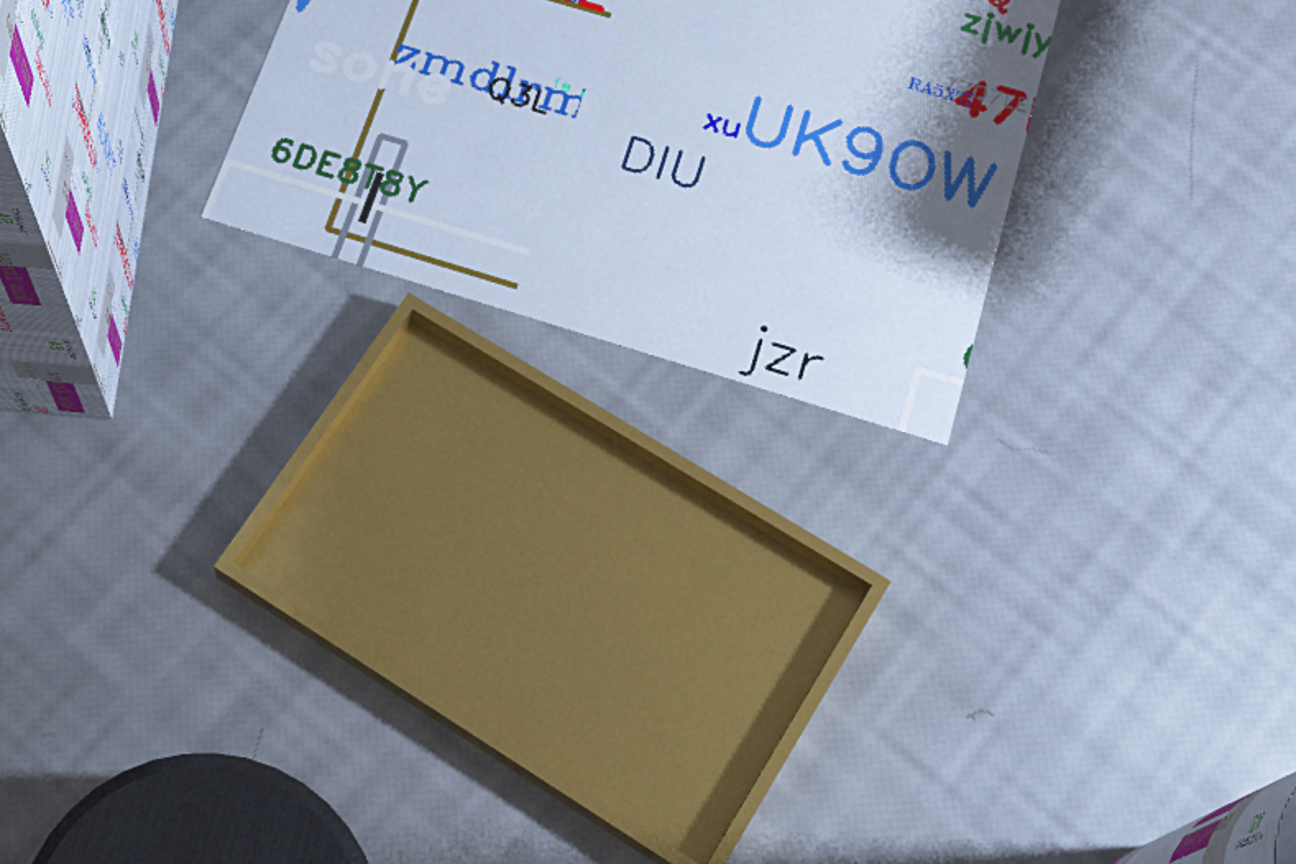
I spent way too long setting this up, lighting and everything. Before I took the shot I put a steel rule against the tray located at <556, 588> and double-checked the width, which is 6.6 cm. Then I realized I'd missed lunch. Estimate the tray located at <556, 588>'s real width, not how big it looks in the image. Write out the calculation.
Physical size = 6.6 cm (your figure)
No estimate is needed, so the answer is 6.6 cm.
